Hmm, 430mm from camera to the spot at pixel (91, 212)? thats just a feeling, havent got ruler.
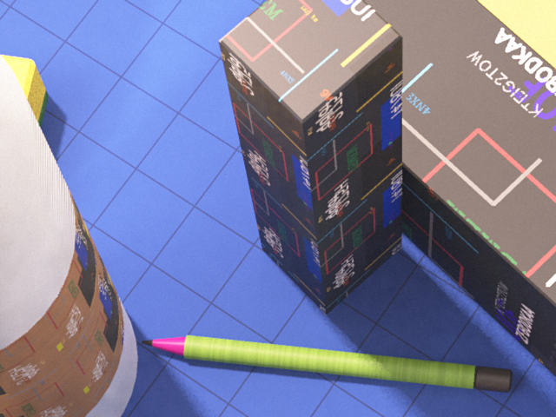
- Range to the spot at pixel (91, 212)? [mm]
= 780
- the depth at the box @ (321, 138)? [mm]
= 593
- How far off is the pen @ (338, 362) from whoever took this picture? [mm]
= 743
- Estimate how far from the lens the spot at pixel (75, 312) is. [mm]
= 631
